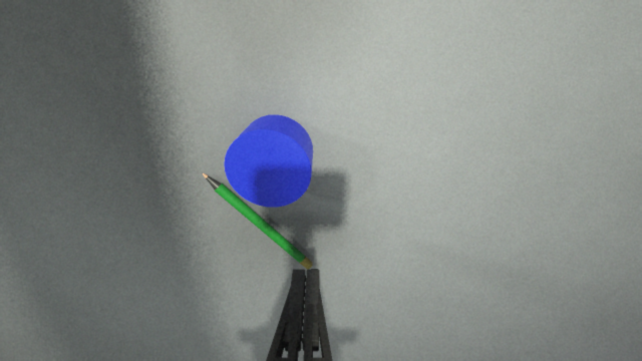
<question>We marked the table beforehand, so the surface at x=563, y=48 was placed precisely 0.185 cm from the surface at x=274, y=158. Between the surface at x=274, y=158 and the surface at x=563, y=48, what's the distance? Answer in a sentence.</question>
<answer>That 0.185 cm doesn't fit this picture. I'd estimate 0.185 m.</answer>
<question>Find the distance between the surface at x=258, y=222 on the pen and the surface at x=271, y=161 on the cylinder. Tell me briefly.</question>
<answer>approx 0.077 m</answer>
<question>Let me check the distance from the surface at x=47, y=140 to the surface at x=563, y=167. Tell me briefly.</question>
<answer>About 0.384 m.</answer>
